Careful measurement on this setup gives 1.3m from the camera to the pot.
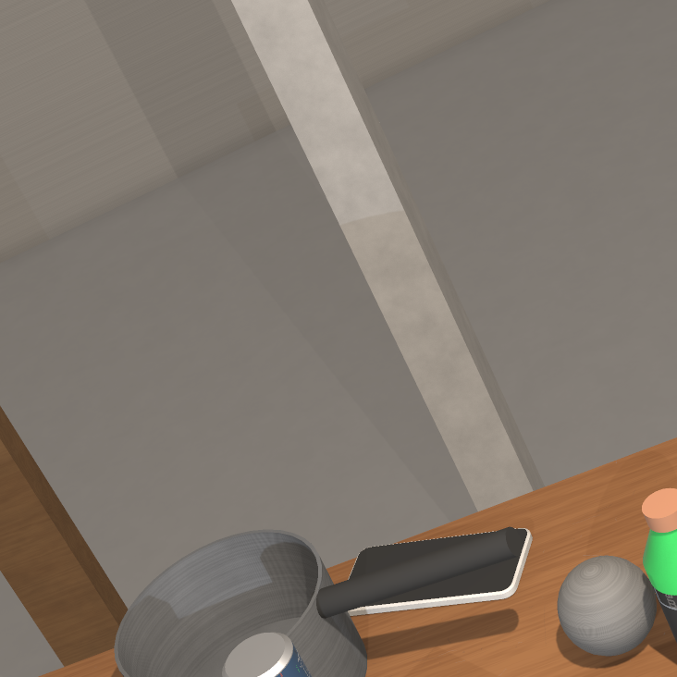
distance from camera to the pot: 1.3m
